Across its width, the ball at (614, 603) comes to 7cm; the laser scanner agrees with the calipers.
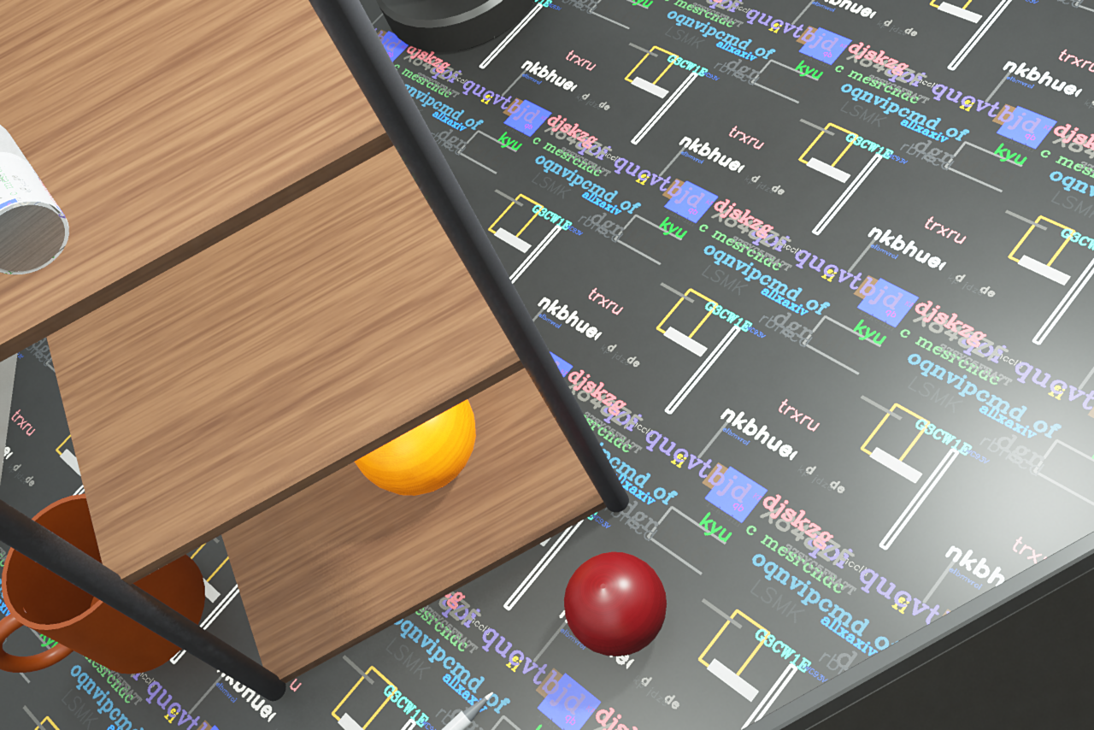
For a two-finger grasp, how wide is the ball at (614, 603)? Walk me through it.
True size = 7.0 cm (from the question)
So the width is 7.0 cm.
